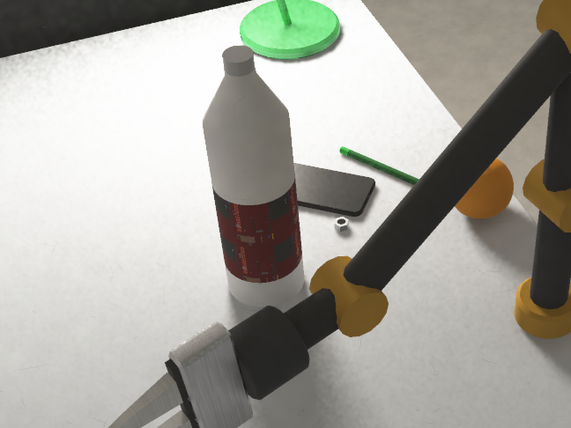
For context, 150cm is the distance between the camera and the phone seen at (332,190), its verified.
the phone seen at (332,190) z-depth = 150cm
